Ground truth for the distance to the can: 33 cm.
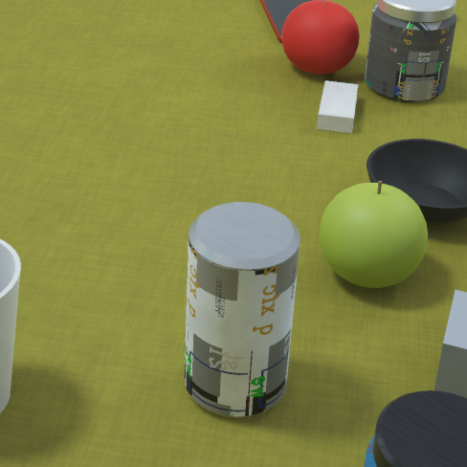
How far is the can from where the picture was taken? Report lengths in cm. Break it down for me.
Distance from the camera = 33.0 cm, as given
There's nothing to calculate: the depth is 33.0 cm.
